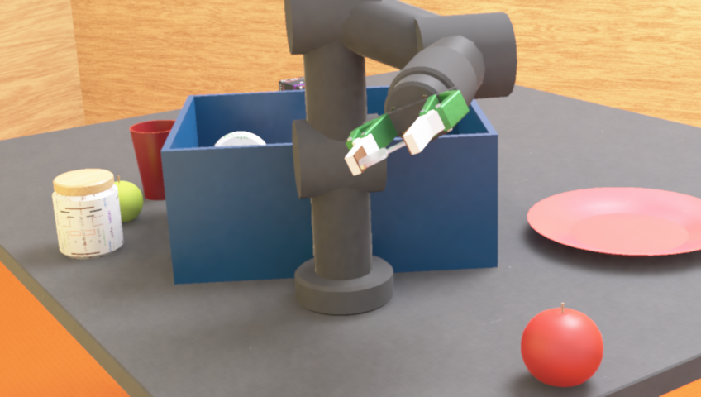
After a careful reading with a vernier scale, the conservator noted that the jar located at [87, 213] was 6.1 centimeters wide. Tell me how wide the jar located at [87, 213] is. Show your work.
Physical size = 6.1 cm, as given
So the width is 6.1 cm.
